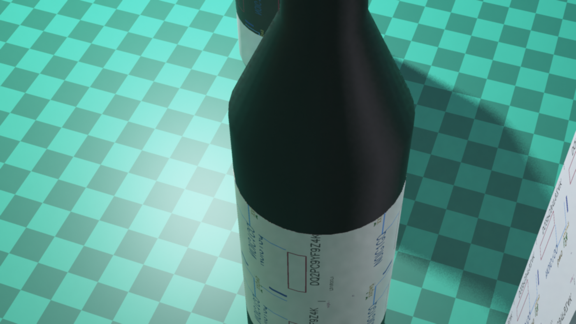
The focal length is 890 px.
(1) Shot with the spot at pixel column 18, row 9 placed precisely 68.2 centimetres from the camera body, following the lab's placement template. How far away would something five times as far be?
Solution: 341 centimetres
